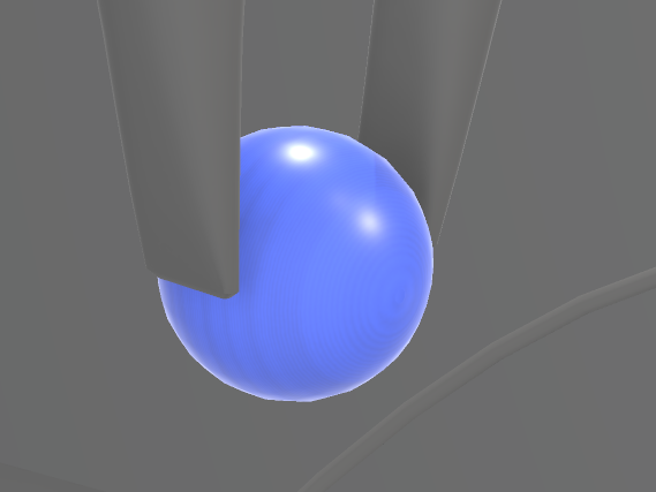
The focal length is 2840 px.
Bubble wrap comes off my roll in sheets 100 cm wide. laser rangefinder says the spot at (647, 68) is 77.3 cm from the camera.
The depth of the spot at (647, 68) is 77.3 cm.
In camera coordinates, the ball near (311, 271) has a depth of 47.8 cm.
